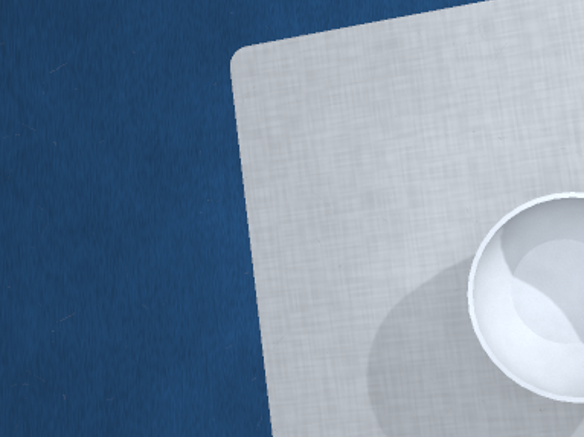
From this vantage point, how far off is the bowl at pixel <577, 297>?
The camera is 0.402m from the bowl at pixel <577, 297>.

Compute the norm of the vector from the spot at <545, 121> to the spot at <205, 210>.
Roughly 0.239m.

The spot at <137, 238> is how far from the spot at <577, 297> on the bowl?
It's about 0.302m.

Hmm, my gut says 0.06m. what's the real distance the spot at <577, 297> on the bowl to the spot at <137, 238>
It comes to 0.302m.

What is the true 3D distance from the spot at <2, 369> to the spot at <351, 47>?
~0.349m

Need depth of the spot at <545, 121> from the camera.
0.413m.

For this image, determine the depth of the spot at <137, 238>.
Somewhere near 0.483m.

